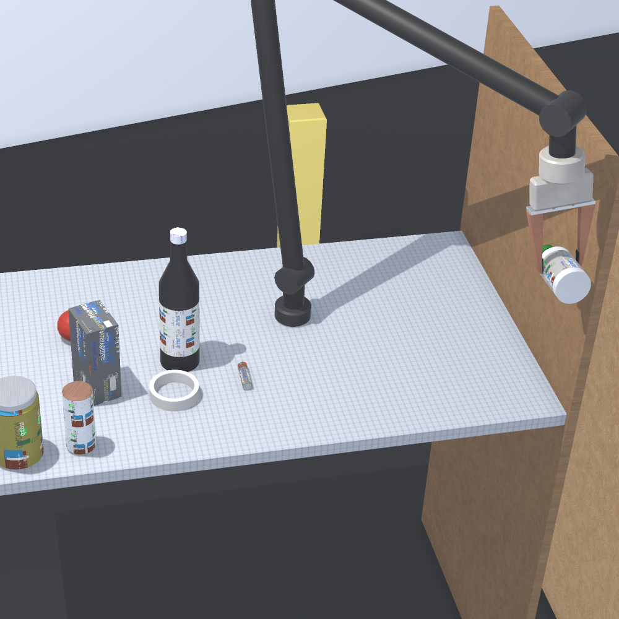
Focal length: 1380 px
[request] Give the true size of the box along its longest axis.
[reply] About 0.19 metres.
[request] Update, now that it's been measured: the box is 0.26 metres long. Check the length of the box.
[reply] 0.26 metres.
